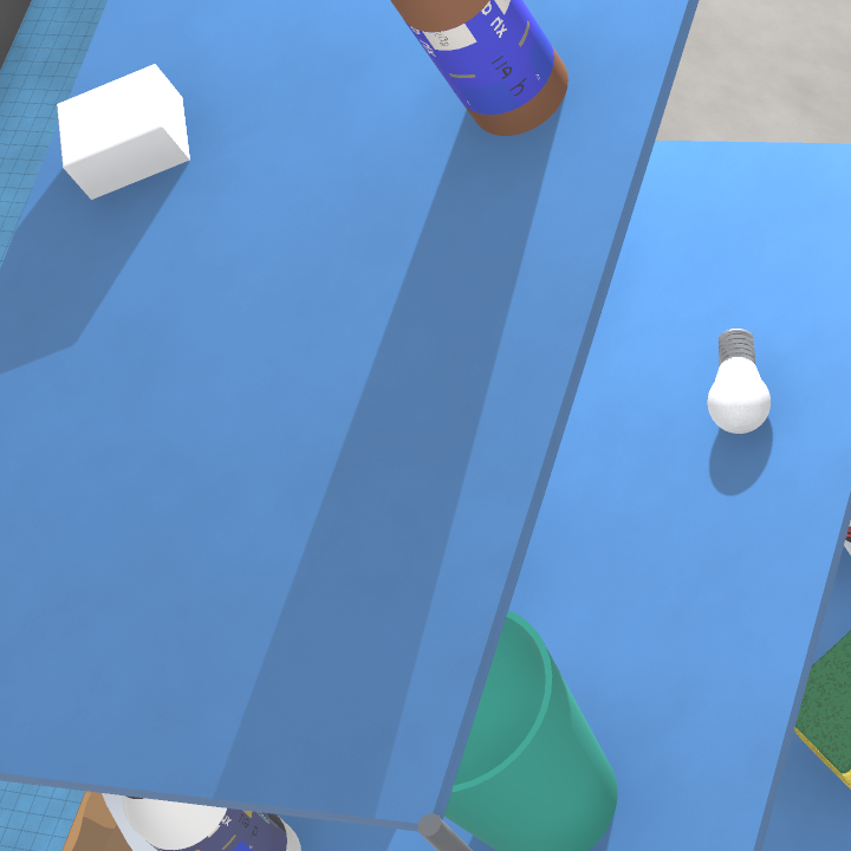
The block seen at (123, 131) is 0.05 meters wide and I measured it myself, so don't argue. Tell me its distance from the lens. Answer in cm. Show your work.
Real size ≈ 5.0 cm, as given
Opposite edges: (61, 156), (183, 107)
Size in the image = sqrt((183 - 61)^2 + (156 - 107)^2) = 131 px
Focal length ≈ 3500 px
Distance = focal length * real size / size in the image = 3500 * 5.0 / 131 = 133.6 cm
